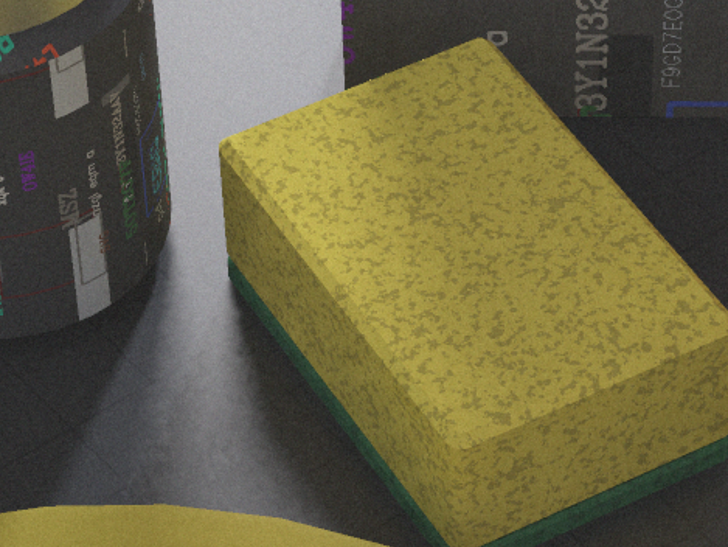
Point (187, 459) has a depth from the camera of 76.3 cm.
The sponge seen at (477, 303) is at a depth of 73.6 cm.
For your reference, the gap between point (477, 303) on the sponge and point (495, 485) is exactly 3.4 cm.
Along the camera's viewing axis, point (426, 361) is 69.3 cm out.
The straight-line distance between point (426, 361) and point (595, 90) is 11.1 cm.
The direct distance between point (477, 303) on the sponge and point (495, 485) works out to 3.4 cm.
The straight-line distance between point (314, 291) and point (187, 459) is 4.1 cm.
